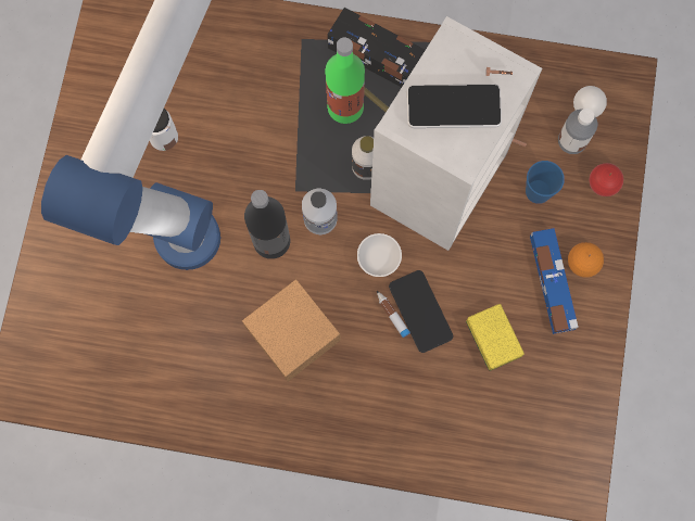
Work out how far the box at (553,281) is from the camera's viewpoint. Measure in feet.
Around 7.1 feet.
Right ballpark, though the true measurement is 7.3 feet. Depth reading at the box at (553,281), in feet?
That's 7.3 feet.
